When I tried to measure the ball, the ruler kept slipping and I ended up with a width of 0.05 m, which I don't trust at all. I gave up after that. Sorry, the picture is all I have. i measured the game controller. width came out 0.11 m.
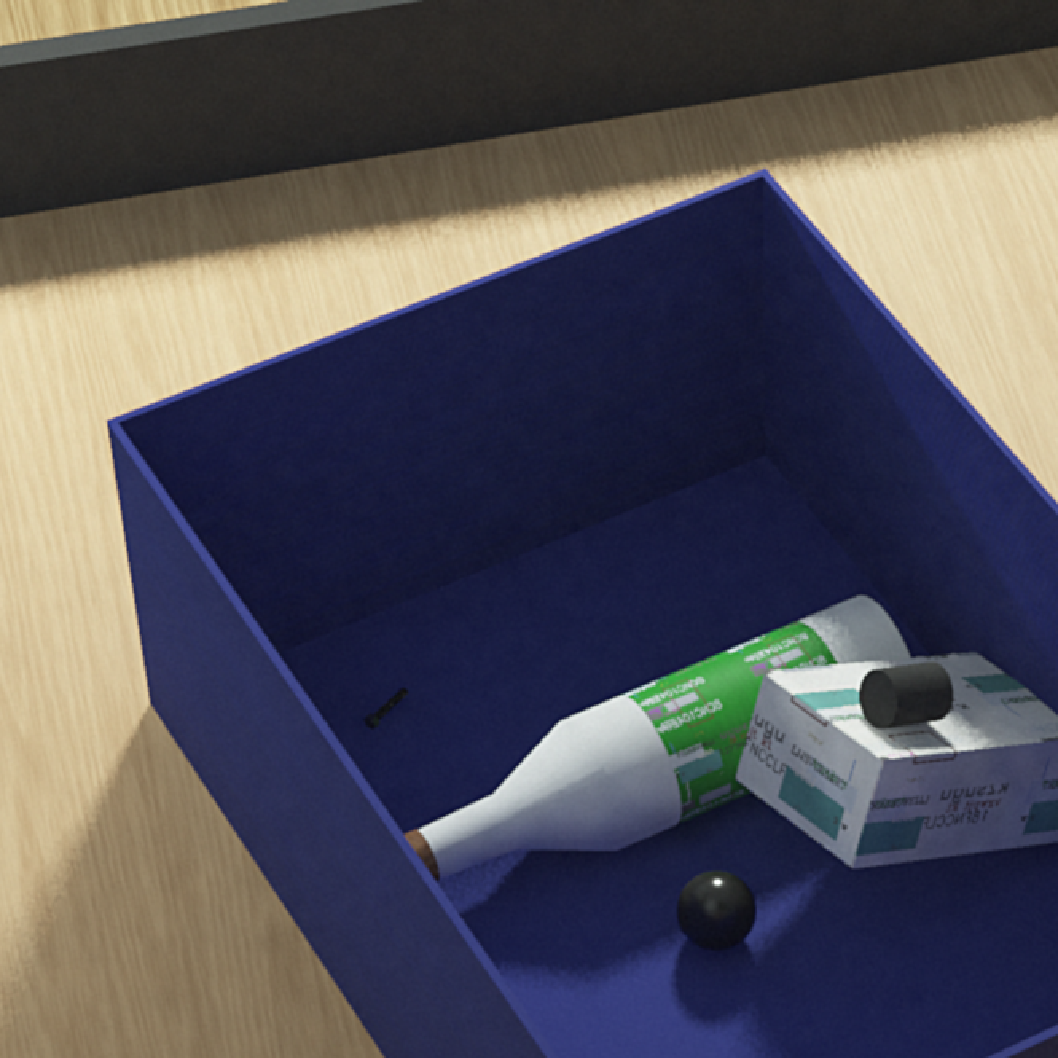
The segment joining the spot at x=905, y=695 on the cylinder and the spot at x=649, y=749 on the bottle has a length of 0.16 m.
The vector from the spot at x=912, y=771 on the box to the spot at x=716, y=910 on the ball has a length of 0.13 m.
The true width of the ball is 0.04 m.
